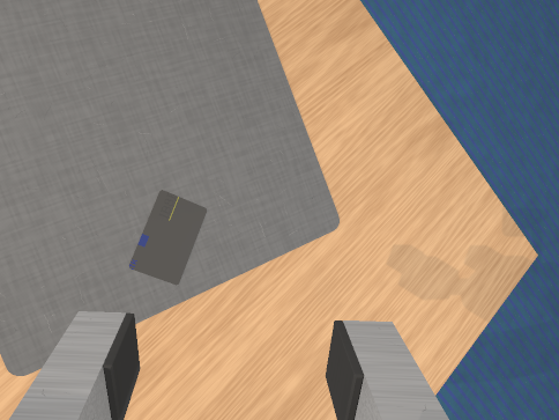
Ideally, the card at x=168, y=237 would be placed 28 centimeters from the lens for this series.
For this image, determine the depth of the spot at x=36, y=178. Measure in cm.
approx. 30.6 cm
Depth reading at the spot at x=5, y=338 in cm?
approx. 28.7 cm
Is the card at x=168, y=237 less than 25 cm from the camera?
no
